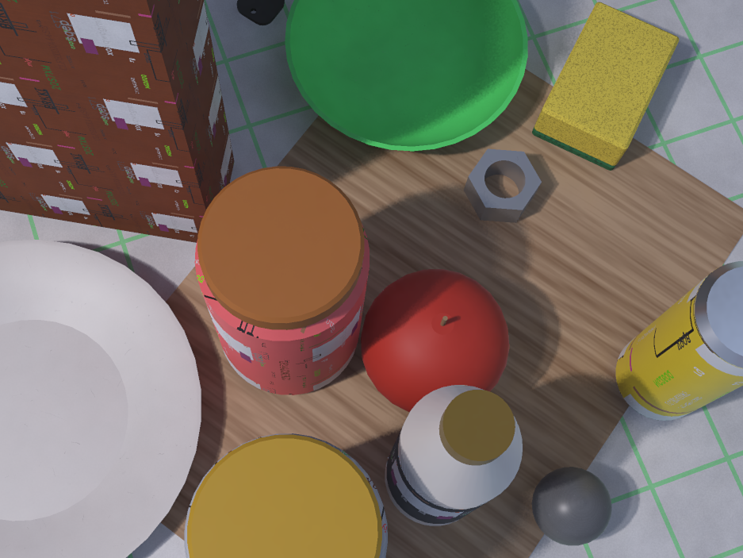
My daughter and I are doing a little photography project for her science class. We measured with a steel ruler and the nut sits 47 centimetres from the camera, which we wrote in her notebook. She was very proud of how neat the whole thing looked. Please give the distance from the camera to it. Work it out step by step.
Distance from the camera = 47.0 cm (as stated)
No estimate is needed, so the answer is 47.0 cm.
